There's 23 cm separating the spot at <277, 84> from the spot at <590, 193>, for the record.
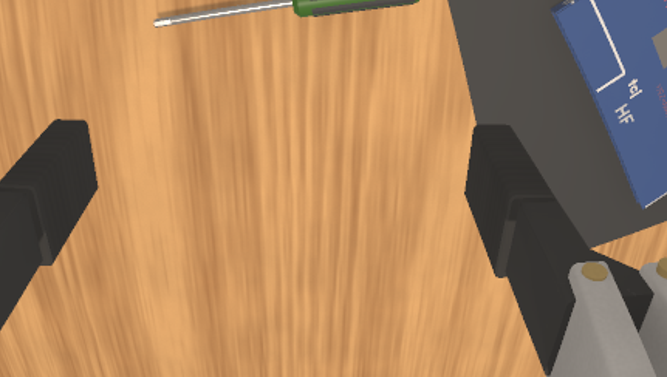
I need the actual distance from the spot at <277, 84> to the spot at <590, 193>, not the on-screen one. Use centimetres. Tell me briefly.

From the spot at <277, 84> to the spot at <590, 193> it is 23 cm.

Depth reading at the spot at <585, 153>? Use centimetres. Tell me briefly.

Seen from the camera, the spot at <585, 153> lies at a depth of 39.5 cm.

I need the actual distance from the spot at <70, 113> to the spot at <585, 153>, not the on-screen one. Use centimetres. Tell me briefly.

The straight-line distance between the spot at <70, 113> and the spot at <585, 153> is 34 cm.

